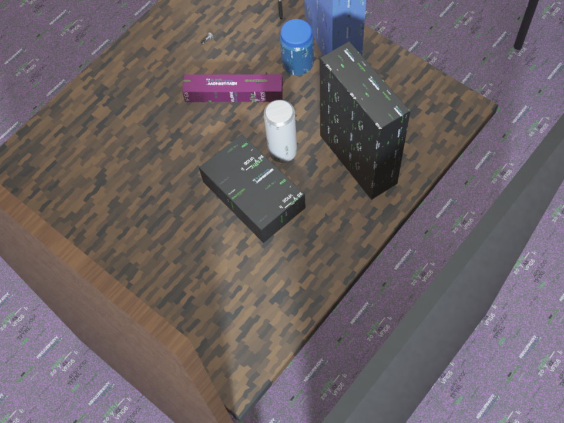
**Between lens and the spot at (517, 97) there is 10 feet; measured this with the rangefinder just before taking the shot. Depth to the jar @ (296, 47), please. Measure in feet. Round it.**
about 6 feet

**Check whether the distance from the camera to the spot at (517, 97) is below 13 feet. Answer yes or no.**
yes

